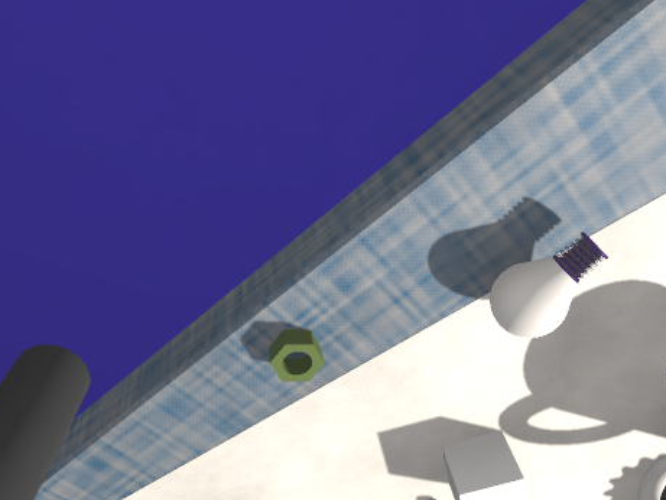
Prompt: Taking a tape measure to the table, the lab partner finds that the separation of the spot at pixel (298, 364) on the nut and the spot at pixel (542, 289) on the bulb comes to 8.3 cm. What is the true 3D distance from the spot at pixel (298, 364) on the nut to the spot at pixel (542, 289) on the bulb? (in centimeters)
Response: 8.3

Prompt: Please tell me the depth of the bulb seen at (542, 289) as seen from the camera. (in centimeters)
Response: 19.9

